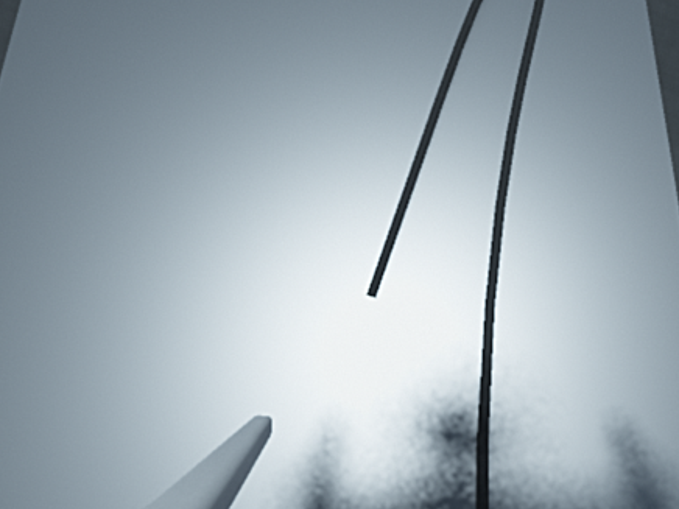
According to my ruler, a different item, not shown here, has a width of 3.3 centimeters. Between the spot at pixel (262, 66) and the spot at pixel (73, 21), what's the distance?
~9.9 centimeters

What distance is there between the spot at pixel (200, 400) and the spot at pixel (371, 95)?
approx 15.2 centimeters

